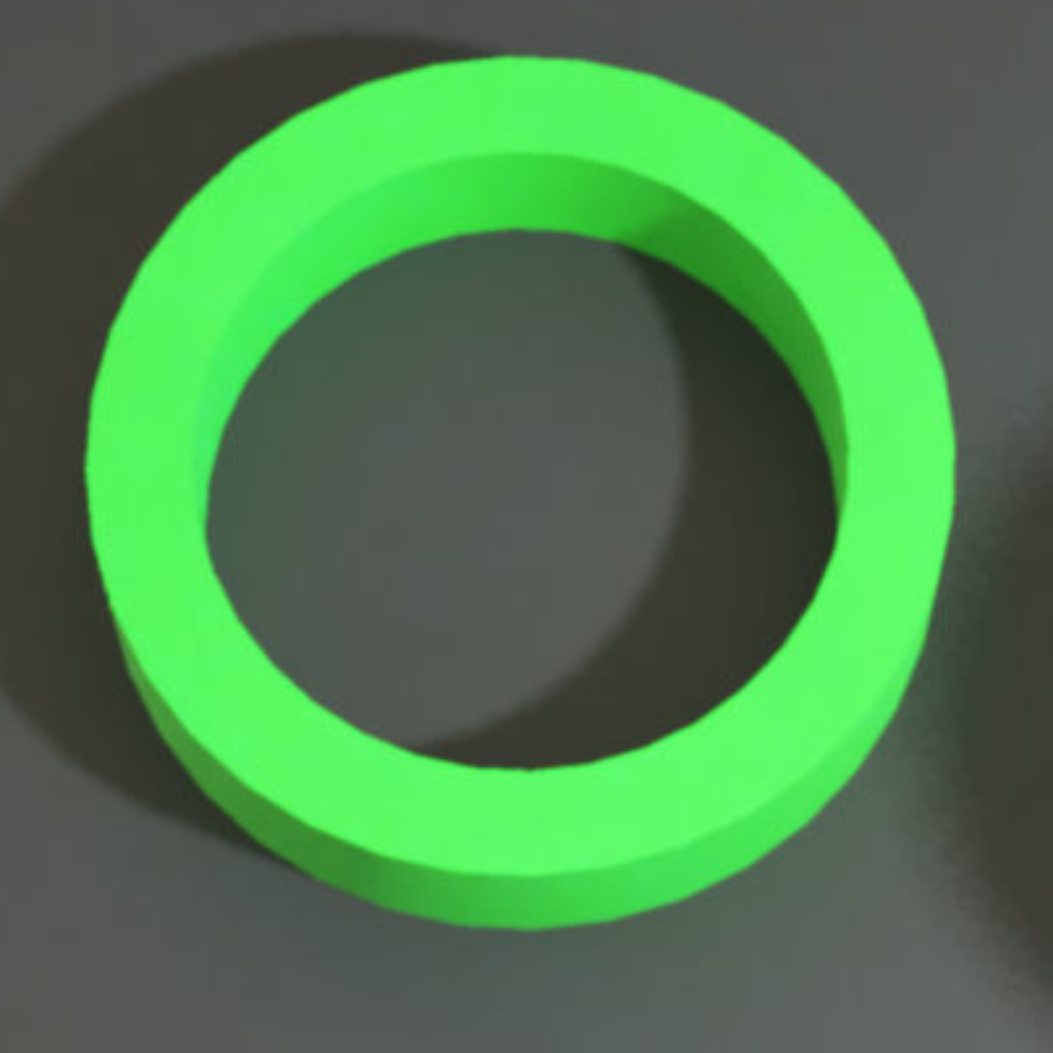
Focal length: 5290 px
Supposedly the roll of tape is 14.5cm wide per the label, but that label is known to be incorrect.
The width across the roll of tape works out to 9.9cm.
